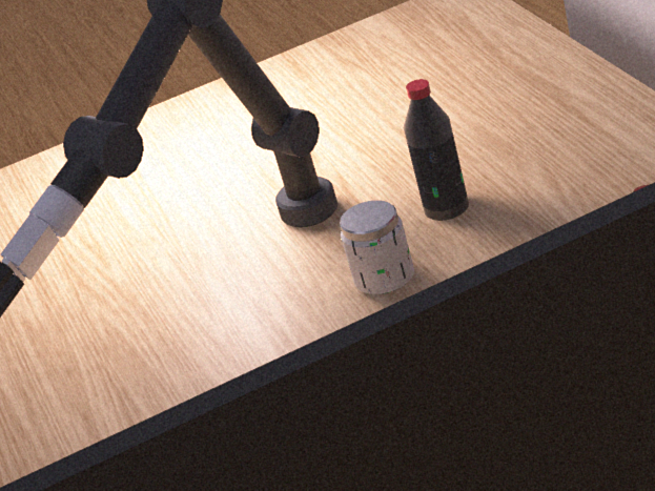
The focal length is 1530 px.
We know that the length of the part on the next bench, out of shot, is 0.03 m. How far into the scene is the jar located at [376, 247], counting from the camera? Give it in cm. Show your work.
True span ≈ 11.8 cm
Edges: (363, 202), (389, 293)
Span in the image = √((389 − 363)² + (293 − 202)²) = 95 px
Distance from the camera = focal length × true span ÷ span in the image = 1530 × 11.8 ÷ 95 = 190.0 cm
